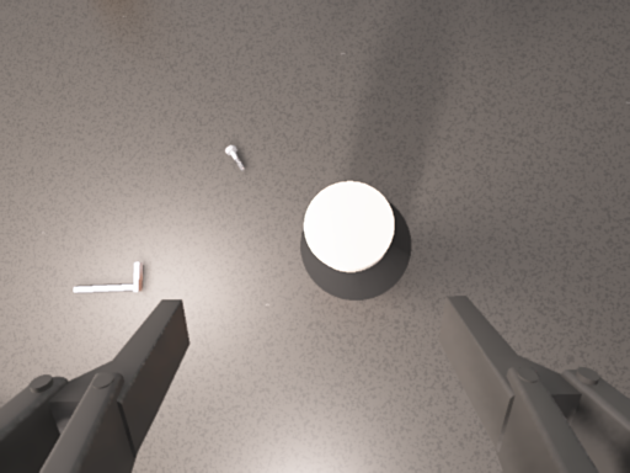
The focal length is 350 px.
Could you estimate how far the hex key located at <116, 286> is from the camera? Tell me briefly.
308 millimeters, roughly.
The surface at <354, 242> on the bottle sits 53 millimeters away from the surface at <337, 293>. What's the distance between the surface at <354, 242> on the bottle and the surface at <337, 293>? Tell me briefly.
53 millimeters, as you mentioned.
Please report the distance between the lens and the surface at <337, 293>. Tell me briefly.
That's 169 millimeters.
